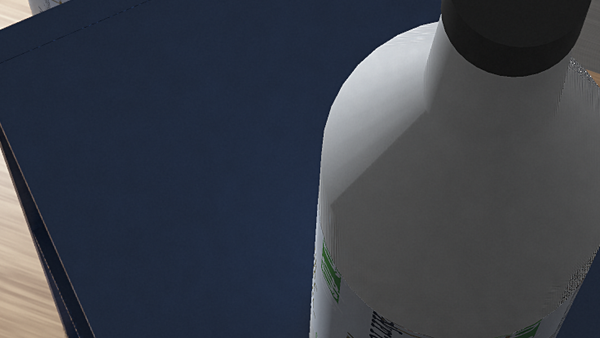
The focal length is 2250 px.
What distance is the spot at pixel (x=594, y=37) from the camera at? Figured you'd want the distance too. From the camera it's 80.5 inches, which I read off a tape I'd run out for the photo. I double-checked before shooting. 80.5 inches from the camera.
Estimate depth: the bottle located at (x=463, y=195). 25.5 inches from the camera.
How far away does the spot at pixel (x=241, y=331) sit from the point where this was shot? Depth: 36.1 inches.
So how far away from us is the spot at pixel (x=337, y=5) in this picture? 37.9 inches.
